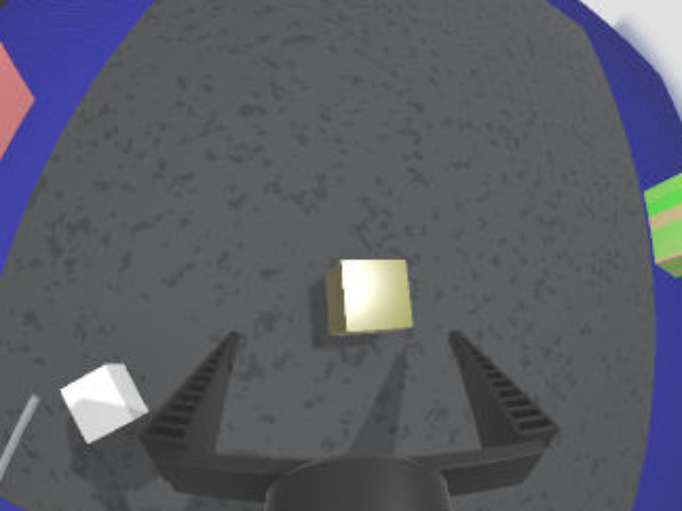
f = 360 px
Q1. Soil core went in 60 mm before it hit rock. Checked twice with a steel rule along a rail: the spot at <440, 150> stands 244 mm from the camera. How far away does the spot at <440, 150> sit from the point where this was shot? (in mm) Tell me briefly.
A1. Depth: 244 millimeters.

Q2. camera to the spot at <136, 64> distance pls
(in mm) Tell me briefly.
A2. Depth: 200 millimeters.

